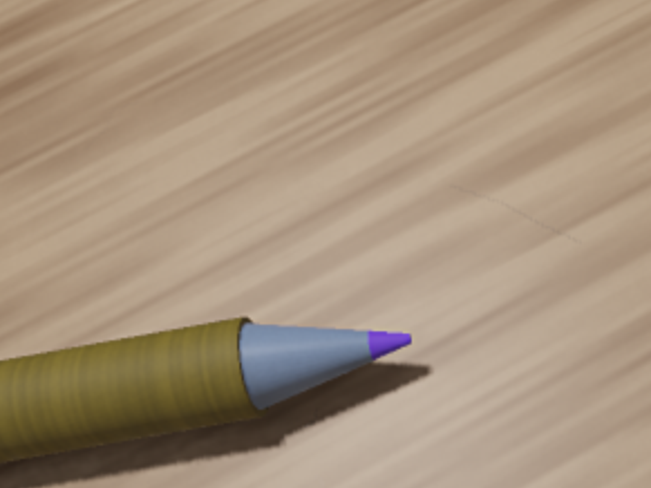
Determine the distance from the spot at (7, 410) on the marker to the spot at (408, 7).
Around 11.1 cm.

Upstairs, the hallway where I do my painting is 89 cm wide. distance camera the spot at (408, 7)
23.4 cm or so.

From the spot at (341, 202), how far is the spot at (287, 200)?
About 1.1 cm apart.

